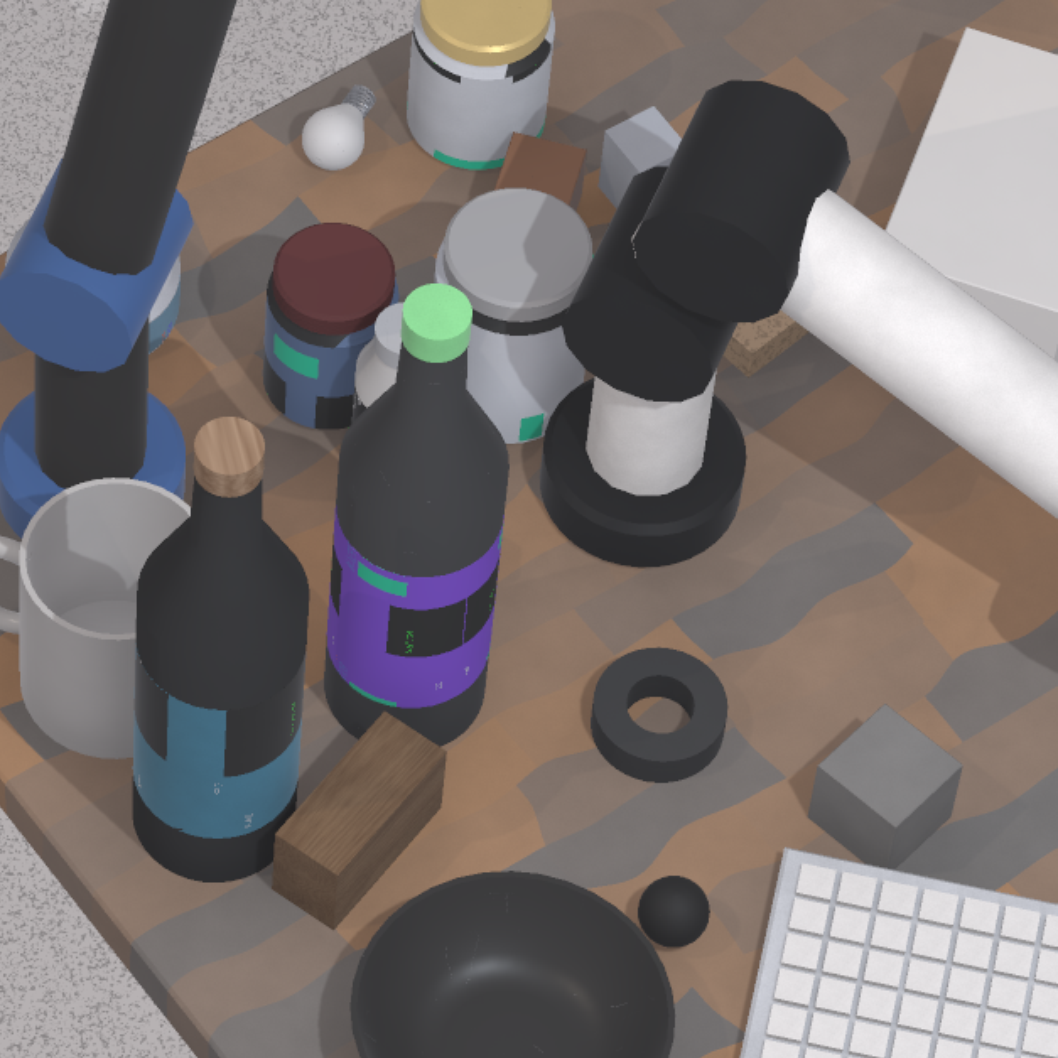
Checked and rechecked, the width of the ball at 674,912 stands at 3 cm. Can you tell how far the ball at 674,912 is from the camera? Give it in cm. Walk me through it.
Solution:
Real size ≈ 3.0 cm (as stated)
Opposite edges: (638, 912), (709, 912)
Apparent size = 709 - 638 = 71 px
Focal length ≈ 6330 px
Distance from the camera = focal length * real size / apparent size = 6330 * 3.0 / 71 = 267.5 cm
